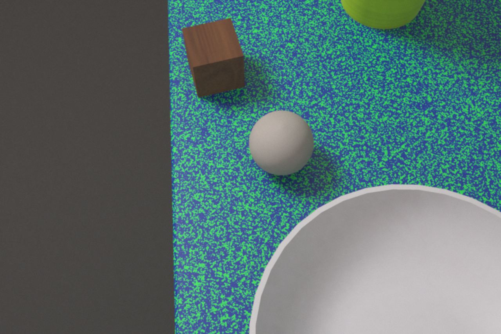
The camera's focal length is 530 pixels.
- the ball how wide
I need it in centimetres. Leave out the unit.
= 3.9
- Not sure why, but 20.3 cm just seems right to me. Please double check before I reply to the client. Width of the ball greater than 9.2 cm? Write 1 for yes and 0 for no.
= 0
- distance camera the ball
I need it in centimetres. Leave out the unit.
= 30.3
